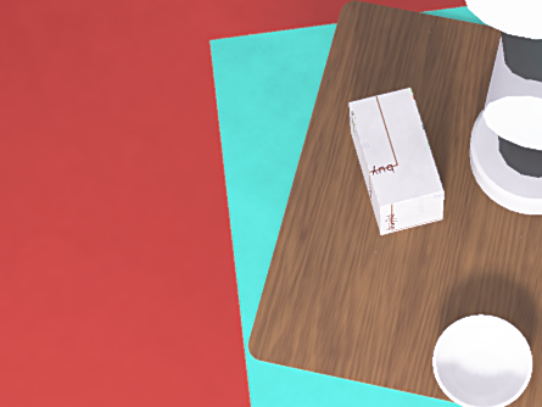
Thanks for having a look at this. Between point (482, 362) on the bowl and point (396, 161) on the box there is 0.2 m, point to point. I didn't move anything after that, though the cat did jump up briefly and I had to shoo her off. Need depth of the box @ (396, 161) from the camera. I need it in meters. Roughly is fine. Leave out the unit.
1.4

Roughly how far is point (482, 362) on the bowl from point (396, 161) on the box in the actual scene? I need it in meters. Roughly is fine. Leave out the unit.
0.2

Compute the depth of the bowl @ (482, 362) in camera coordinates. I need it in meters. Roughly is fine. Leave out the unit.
1.4

